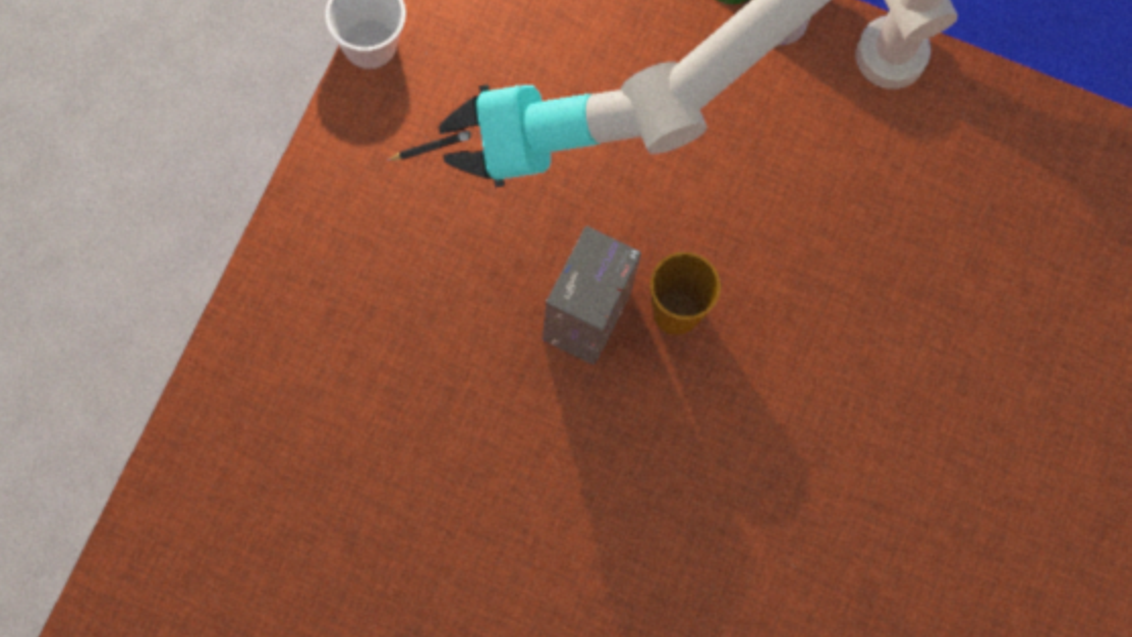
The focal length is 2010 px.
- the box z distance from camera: 2.05 m
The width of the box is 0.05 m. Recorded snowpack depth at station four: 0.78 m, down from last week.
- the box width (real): 0.05 m
